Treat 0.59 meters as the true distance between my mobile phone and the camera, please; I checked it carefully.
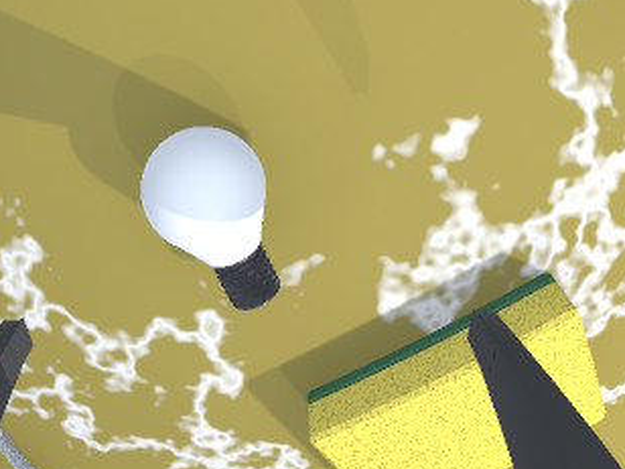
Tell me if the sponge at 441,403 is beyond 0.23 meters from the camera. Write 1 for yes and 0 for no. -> 0
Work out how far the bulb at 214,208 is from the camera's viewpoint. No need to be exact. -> 0.13 meters
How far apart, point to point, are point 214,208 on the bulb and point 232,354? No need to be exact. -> 0.08 meters
